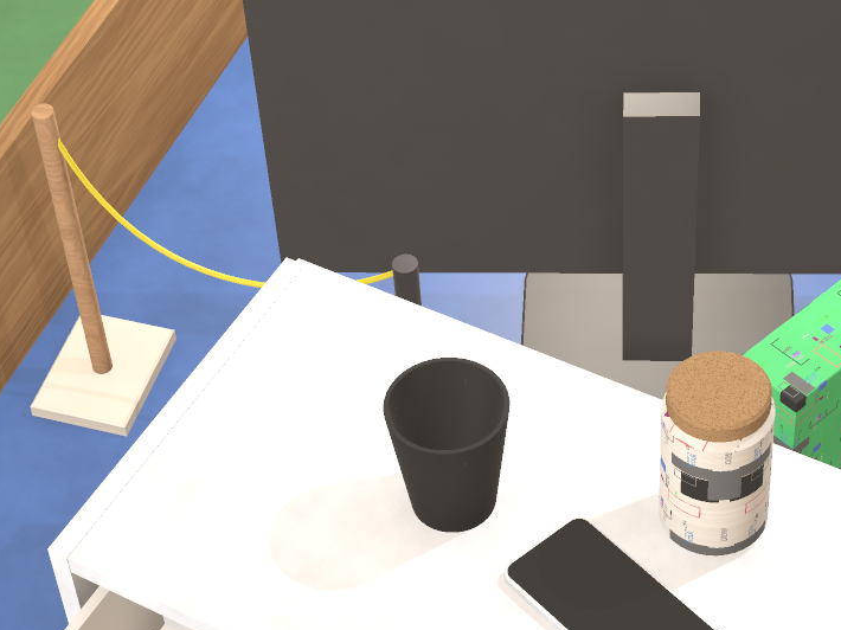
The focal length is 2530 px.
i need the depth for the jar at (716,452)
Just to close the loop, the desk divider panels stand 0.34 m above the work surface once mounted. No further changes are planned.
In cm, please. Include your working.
Physical span ≈ 6.6 cm
Endpoints: (660, 451), (771, 454)
Span in the image = √((771 − 660)² + (454 − 451)²) = 111 px
Distance = focal length × physical span / span in the image = 2530 × 6.6 / 111 = 150.4 cm
